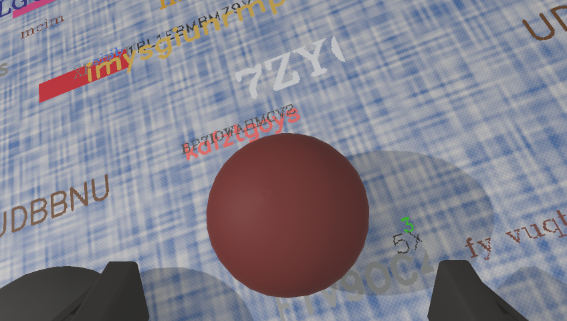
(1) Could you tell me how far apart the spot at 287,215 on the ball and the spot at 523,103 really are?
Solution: 13.9 centimetres
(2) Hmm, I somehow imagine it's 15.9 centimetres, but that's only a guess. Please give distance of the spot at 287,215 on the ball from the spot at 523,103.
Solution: 13.9 centimetres
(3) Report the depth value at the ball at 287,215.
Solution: 12 centimetres
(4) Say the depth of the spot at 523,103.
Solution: 18 centimetres
